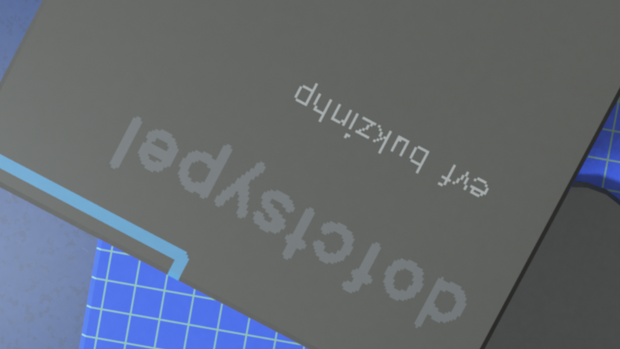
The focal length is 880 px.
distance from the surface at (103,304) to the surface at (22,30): 100 centimetres.
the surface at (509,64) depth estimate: 11 centimetres.
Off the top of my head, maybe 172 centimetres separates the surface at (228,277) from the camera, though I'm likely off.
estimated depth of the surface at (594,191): 33 centimetres.
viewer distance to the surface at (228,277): 11 centimetres.
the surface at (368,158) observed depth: 11 centimetres.
